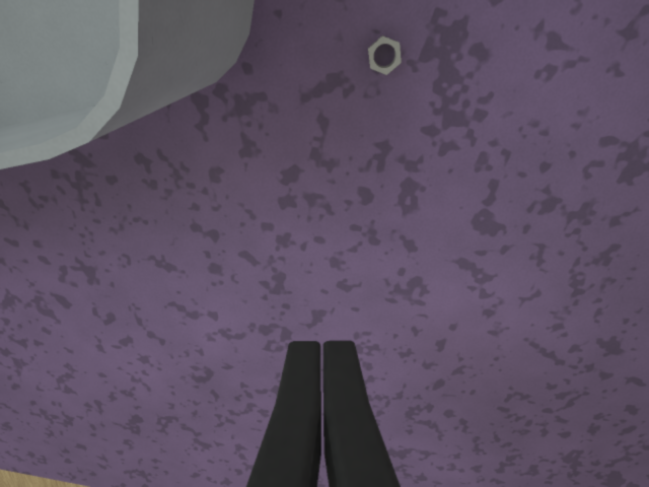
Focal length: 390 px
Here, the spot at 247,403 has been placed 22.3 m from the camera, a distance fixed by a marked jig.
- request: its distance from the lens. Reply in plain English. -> Roughly 22.3 cm. The 22.3 m figure must have the wrong number or unit.
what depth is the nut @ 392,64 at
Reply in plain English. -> Depth: 12.4 cm.
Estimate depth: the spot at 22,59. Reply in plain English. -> I'd estimate 13.5 cm.
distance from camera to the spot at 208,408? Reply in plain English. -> Approximately 22.8 cm.
